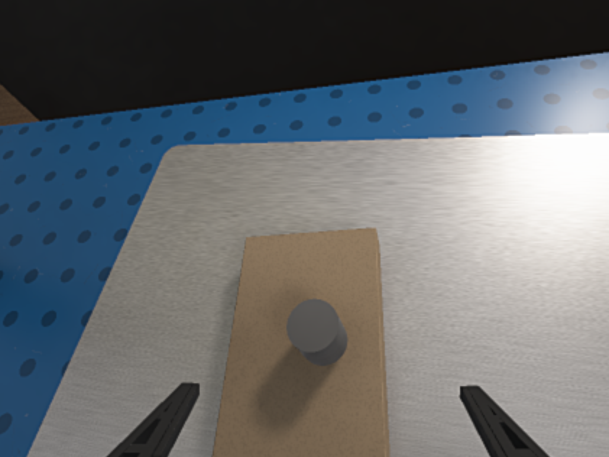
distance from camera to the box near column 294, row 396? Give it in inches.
about 9.3 in
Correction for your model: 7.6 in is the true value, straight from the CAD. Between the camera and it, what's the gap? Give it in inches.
7.6 in
